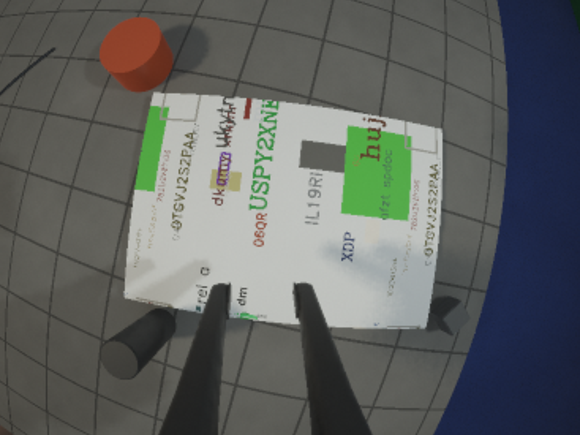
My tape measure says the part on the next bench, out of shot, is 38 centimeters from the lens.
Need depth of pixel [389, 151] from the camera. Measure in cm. 18.4
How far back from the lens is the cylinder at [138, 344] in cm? 12.6
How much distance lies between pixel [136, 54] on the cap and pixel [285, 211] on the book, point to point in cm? 13.2
